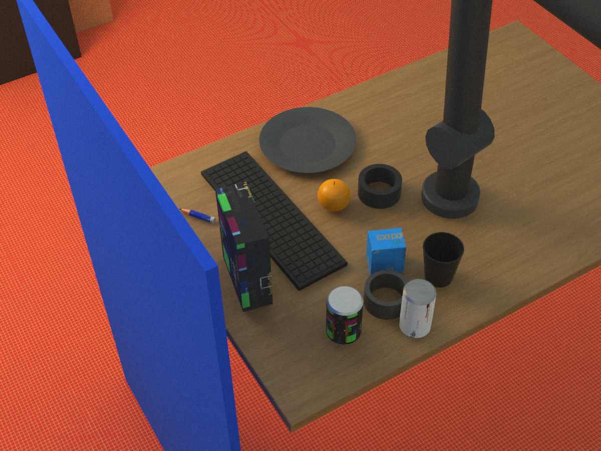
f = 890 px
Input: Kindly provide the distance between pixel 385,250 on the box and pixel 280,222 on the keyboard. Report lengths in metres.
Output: about 0.3m
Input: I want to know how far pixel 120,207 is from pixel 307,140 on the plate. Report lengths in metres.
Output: about 0.7m
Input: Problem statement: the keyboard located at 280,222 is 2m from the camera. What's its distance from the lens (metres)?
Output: 2m
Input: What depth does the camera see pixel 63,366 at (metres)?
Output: about 2.7m
